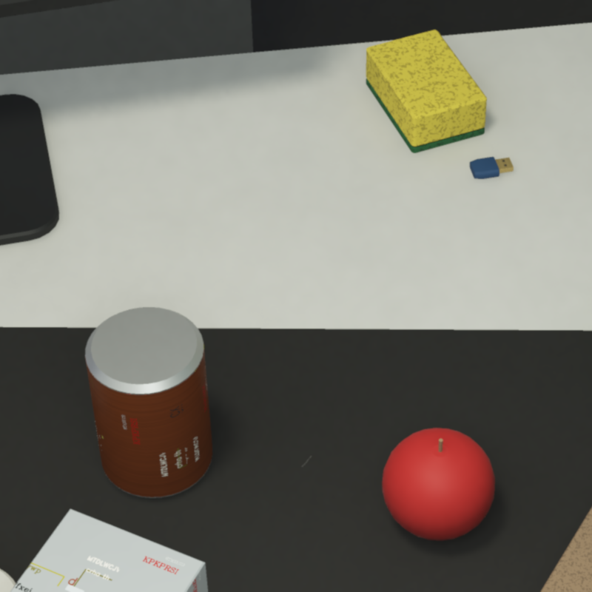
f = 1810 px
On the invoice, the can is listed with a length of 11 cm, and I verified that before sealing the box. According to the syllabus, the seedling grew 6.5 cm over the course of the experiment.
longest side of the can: 11 cm
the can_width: 6.3 cm
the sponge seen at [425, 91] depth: 122.9 cm
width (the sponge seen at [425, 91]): 6.2 cm
